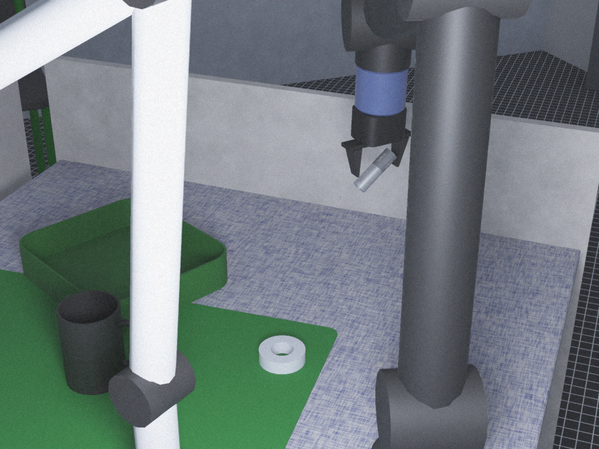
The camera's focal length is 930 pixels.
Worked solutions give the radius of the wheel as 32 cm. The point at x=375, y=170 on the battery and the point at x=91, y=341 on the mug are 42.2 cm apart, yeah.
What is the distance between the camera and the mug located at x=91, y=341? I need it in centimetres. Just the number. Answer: 109.9
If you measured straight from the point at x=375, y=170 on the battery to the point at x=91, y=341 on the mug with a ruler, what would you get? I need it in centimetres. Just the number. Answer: 42.2
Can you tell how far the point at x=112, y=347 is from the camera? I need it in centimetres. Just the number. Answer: 111.9
